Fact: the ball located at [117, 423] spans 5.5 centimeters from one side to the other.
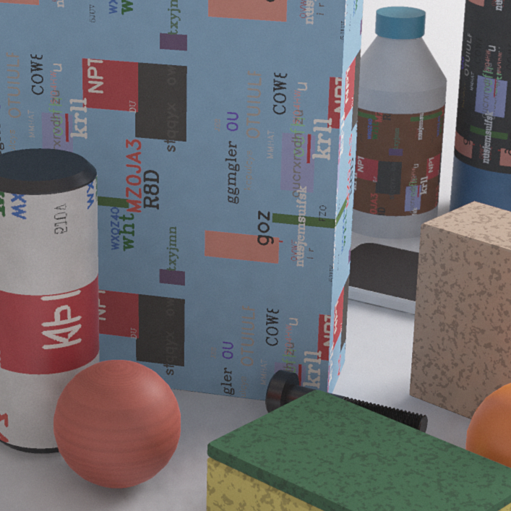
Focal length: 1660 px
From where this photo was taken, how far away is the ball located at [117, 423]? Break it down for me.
Actual span: about 5.5 cm (as stated)
Edge pixels: (53, 424), (180, 424)
Span in the image = 180 - 53 = 127 px
Distance from the camera = focal length * actual span / span in the image = 1660 * 5.5 / 127 = 71.9 cm
